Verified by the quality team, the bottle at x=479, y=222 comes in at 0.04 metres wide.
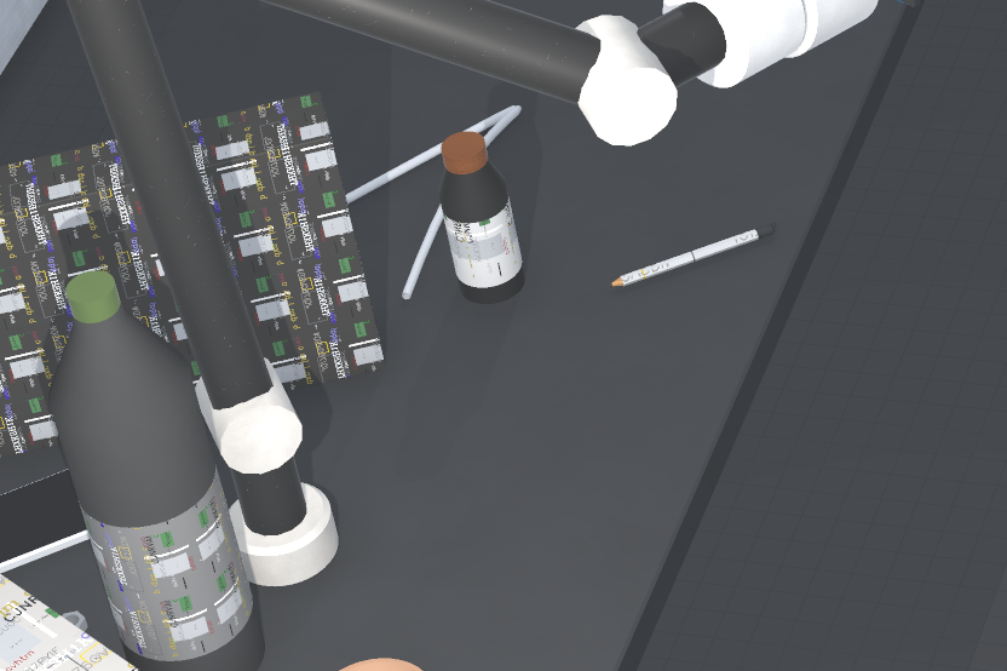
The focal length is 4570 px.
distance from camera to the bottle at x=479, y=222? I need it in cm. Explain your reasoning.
True span = 4.0 cm (your figure)
Edges: (446, 224), (511, 210)
Span in the image = sqrt((511 - 446)**2 + (224 - 210)**2) = 66 px
Depth = focal length * true span / span in the image = 4570 * 4.0 / 66 = 277.0 cm
